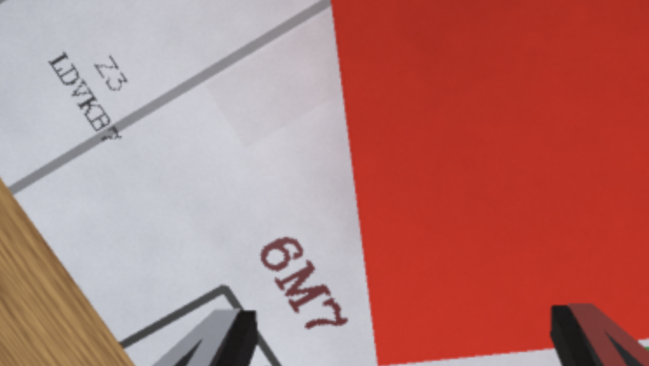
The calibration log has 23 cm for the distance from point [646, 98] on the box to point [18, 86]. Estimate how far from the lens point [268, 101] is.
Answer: About 33.5 cm.
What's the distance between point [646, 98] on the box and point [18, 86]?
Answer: 23 cm.
